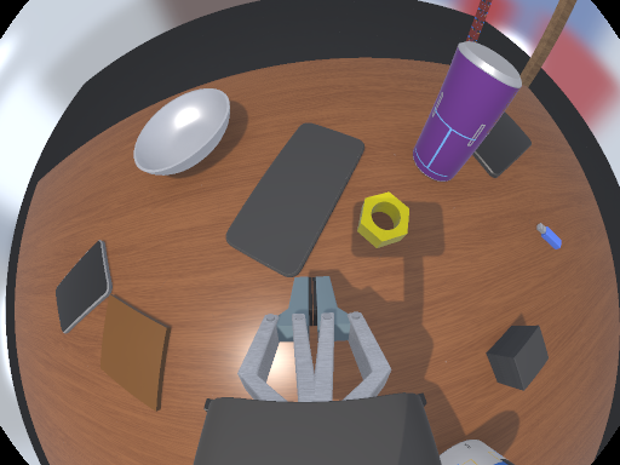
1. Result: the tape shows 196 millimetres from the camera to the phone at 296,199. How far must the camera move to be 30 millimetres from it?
166 millimetres
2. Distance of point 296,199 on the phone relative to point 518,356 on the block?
237 millimetres
